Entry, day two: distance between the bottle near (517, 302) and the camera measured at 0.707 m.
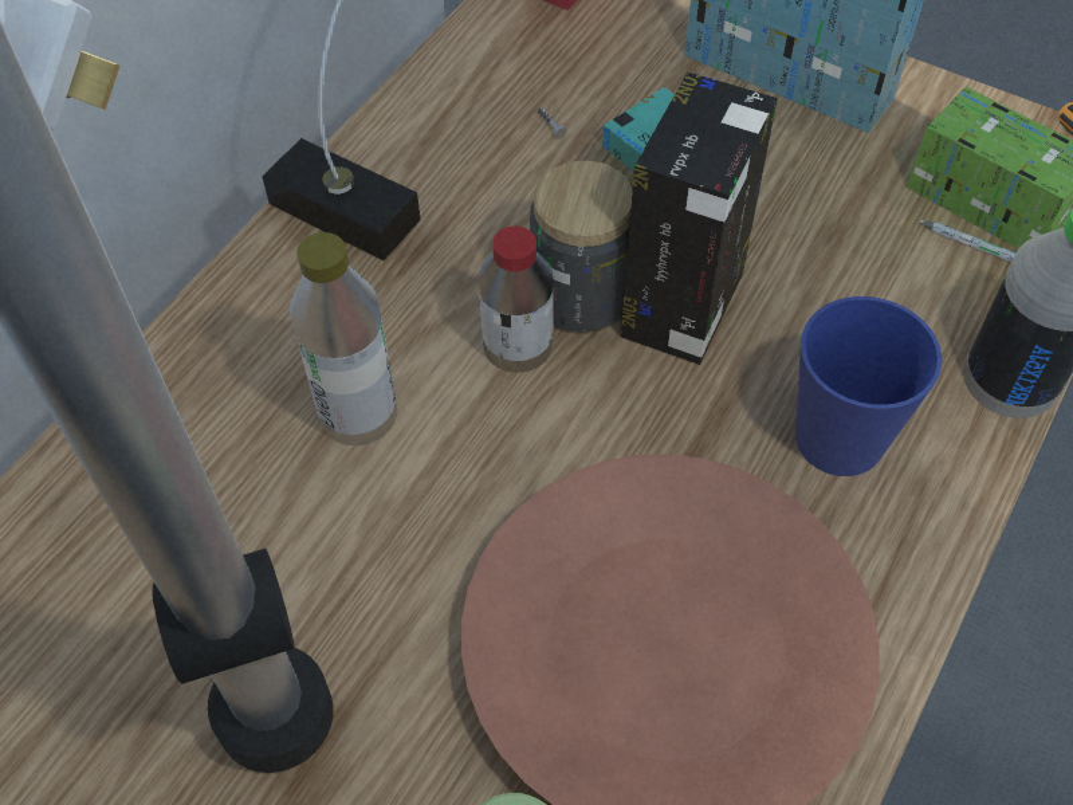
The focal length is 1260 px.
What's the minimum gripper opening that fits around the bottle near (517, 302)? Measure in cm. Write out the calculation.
Distance = 70.7 cm (as stated)
Endpoints: (480, 299), (551, 299)
Size in pixels = 551 − 480 = 71 px
Physical size = distance × size in pixels / focal length = 70.7 × 71 / 1260 = 4.0 cm
